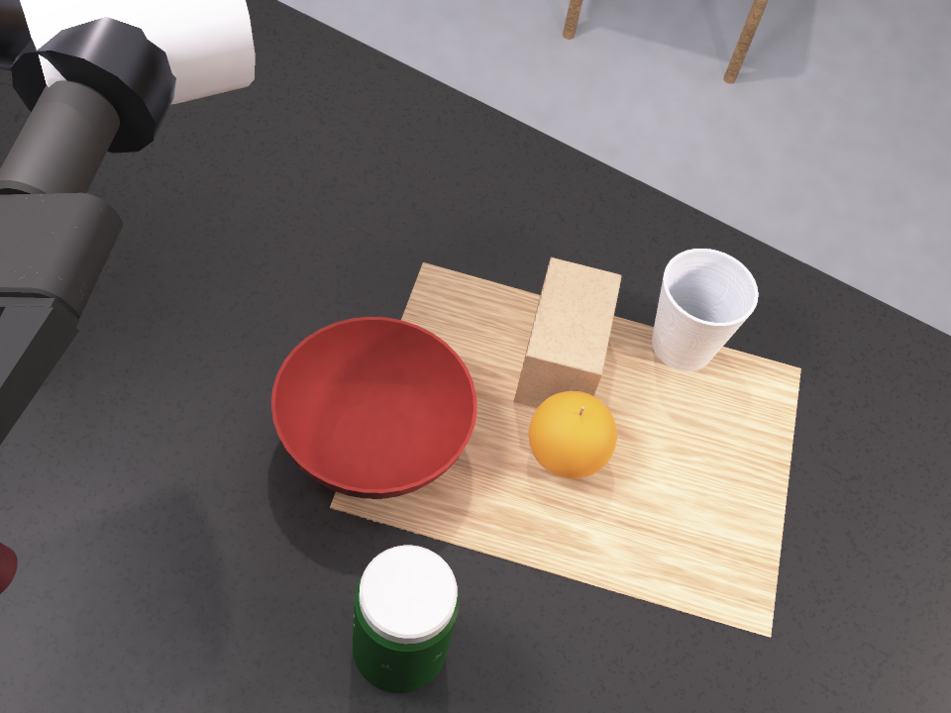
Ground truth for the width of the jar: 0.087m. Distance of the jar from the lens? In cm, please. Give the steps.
True size = 8.7 cm (given)
Opposite edges: (353, 616), (453, 622)
Size in the image = sqrt((453 - 353)^2 + (622 - 616)^2) = 100 px
Focal length ≈ 1090 px
Distance from the camera = focal length * true size / size in the image = 1090 * 8.7 / 100 = 94.8 cm
